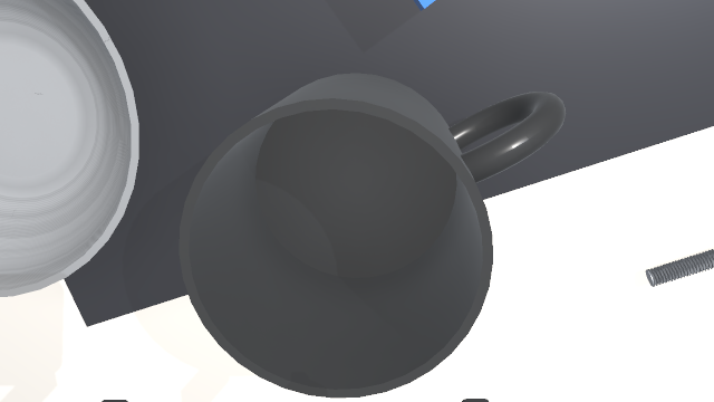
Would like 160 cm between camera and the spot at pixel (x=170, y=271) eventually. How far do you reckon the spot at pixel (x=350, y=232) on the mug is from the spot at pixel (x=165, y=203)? 8.3 cm.
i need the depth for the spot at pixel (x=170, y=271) 30.8 cm.
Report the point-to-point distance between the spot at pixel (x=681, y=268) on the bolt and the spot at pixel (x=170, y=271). 22.2 cm.
